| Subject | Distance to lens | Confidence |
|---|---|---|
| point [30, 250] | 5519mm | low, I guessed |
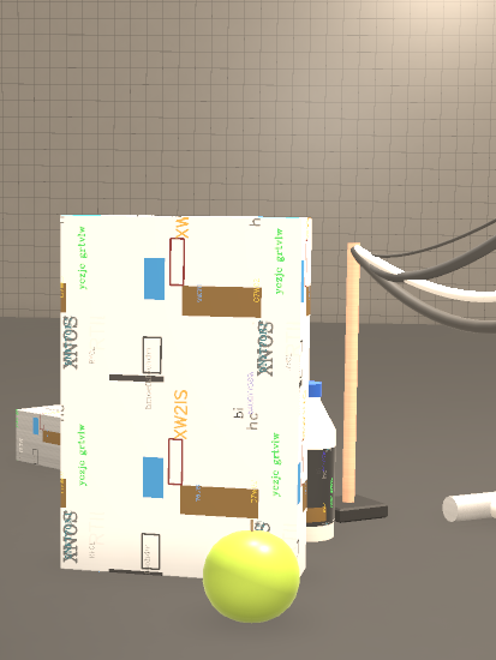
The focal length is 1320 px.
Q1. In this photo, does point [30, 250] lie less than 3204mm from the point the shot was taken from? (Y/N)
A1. N

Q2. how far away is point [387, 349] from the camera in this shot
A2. The camera sees point [387, 349] at a depth of 3313mm.

